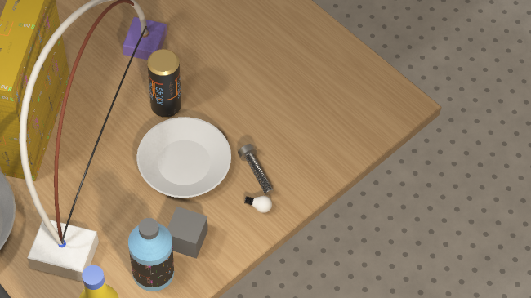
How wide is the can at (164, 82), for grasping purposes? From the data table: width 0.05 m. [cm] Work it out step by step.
Real size = 5.0 cm, as given
No estimate is needed, so the answer is 5.0 cm.
